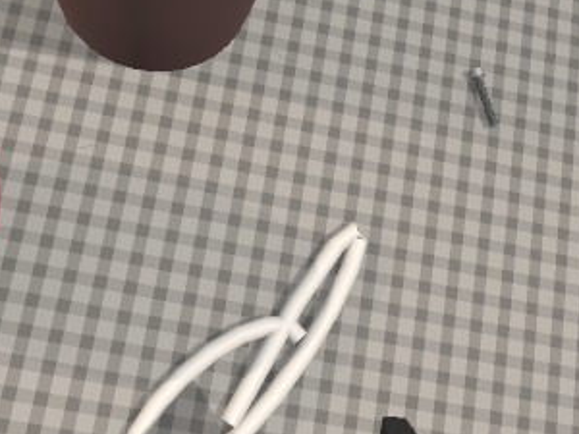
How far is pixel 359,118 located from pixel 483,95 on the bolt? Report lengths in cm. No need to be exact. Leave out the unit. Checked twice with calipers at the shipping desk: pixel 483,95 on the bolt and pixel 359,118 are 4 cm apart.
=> 4
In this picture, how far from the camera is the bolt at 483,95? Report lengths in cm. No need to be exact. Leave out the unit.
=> 22
